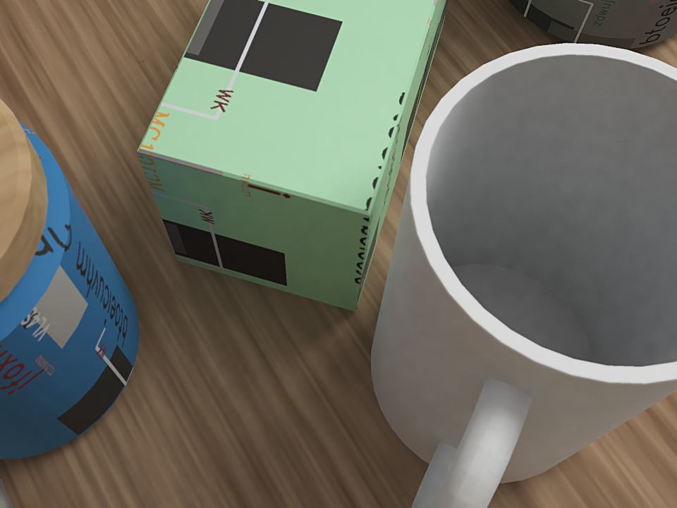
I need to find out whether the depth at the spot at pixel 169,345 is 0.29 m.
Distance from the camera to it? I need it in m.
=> Its depth is about 0.257 m.
